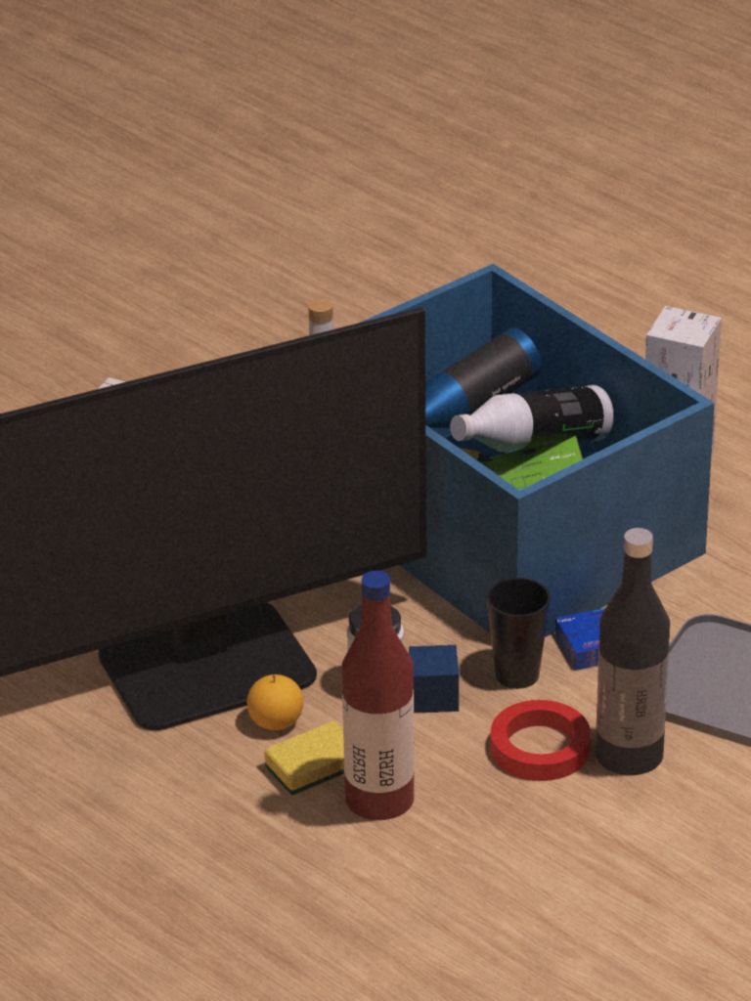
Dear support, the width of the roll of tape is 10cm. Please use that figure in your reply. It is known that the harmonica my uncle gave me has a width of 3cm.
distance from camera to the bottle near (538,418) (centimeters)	342
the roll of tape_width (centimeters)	10
